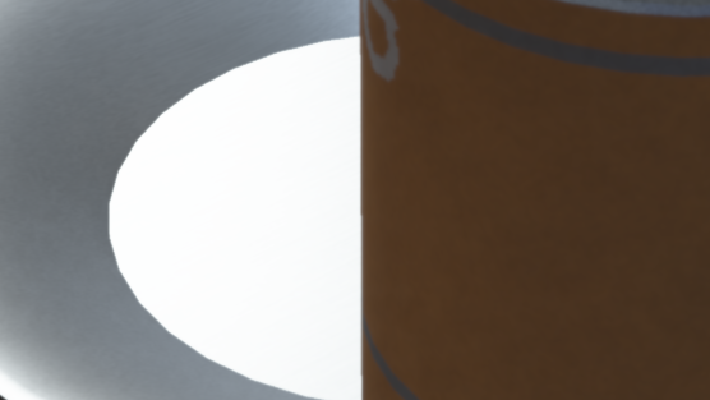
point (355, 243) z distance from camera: 18 inches
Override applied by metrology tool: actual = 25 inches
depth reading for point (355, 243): 25 inches
